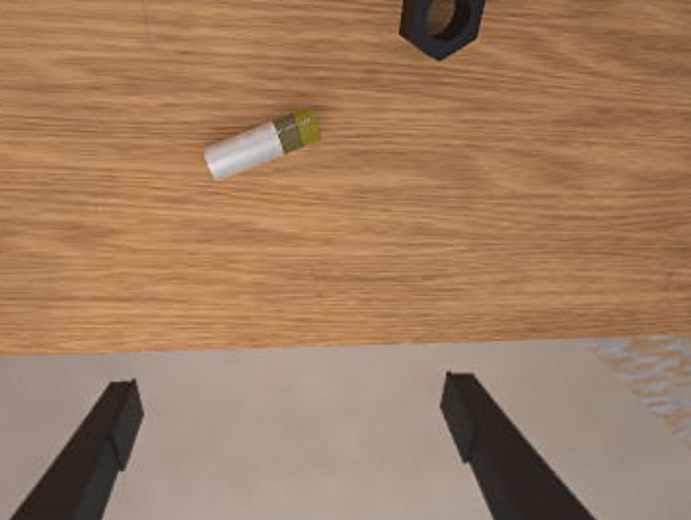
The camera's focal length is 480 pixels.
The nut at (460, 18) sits 297 mm from the camera.
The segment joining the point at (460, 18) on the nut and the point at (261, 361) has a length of 681 mm.
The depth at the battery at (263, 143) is 290 mm.
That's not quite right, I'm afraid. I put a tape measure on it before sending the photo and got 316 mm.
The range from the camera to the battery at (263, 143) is 316 mm.
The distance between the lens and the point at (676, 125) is 424 mm.
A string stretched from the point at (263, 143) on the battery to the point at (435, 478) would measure 658 mm.
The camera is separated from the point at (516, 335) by 512 mm.
